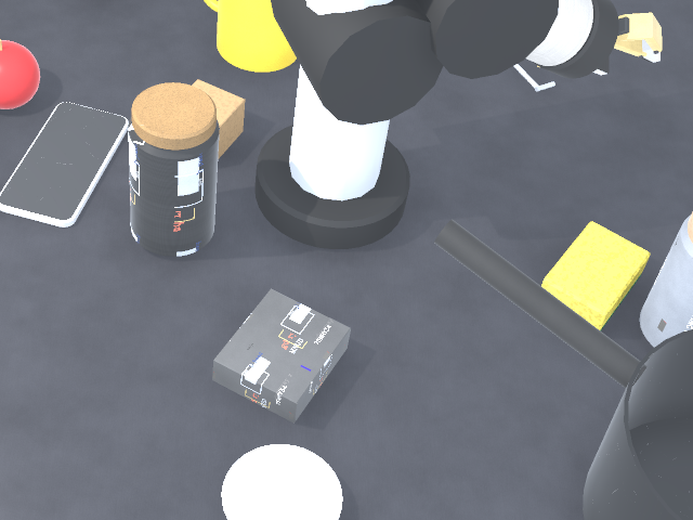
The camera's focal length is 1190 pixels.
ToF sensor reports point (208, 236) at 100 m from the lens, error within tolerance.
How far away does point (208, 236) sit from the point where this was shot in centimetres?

100 m can't be right. It looks like about 99.7 centimetres.

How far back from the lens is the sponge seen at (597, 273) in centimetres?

approx. 99.7 centimetres

